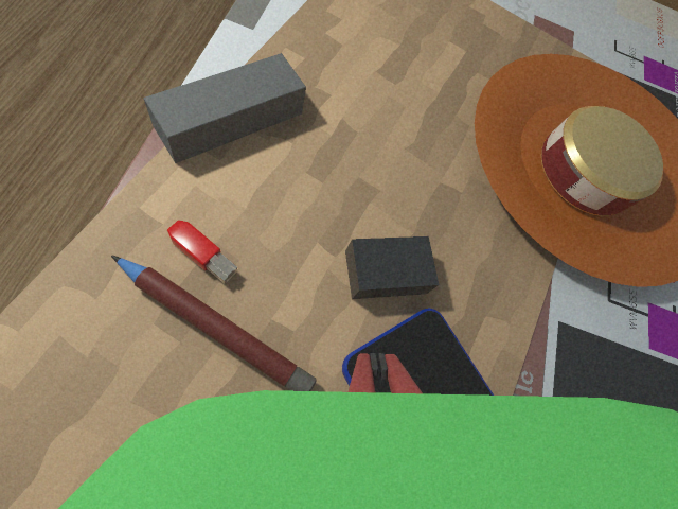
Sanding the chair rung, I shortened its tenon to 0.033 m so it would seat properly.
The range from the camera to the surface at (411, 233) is 0.293 m.
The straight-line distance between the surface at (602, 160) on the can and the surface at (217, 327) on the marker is 0.294 m.
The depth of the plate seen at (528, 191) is 0.317 m.
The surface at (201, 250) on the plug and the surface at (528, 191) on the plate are 0.244 m apart.
